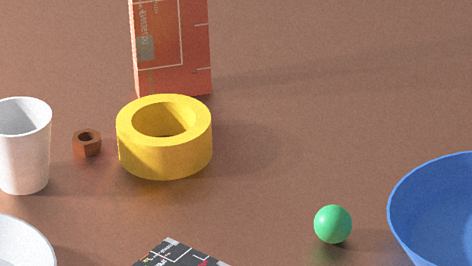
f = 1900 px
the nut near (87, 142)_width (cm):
3
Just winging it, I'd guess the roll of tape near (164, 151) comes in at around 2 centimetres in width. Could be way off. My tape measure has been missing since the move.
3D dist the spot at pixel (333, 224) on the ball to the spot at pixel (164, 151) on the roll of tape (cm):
23
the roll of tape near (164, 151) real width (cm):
11
